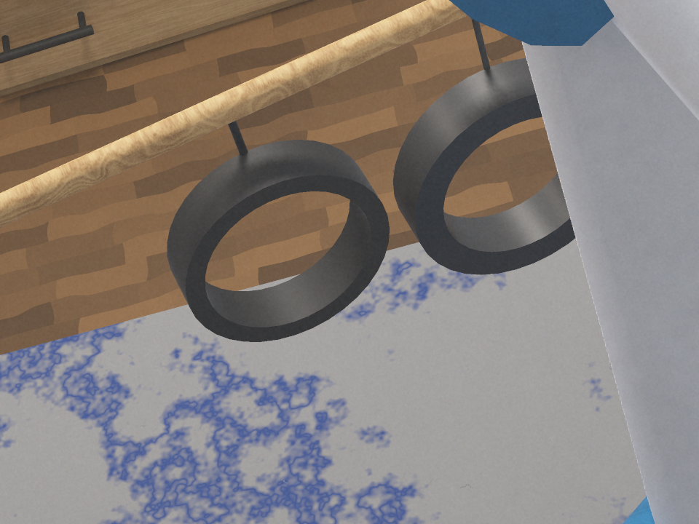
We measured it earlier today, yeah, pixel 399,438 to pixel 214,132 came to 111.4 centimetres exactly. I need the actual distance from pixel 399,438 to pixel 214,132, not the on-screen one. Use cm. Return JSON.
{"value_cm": 111.4}

